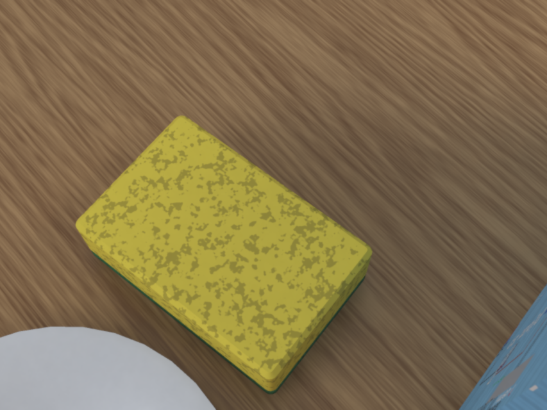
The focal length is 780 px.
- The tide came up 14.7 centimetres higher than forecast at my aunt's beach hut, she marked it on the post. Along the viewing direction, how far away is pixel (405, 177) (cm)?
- around 34 centimetres
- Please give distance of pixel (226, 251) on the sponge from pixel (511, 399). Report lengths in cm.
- around 13.5 centimetres
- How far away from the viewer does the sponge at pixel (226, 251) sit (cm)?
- around 29.3 centimetres
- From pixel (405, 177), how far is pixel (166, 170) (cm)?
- around 10.6 centimetres
